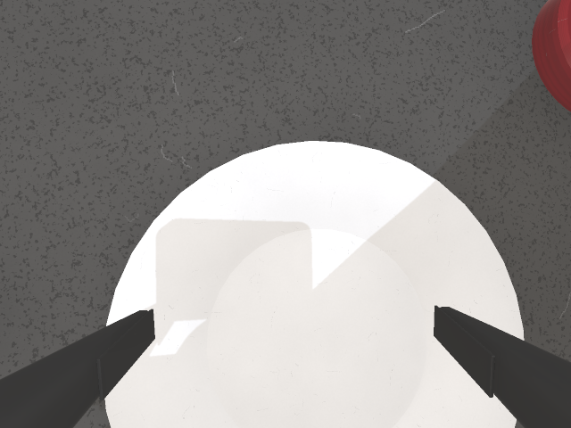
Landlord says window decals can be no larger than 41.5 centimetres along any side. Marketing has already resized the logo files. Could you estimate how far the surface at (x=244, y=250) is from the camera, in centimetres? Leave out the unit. 16.5
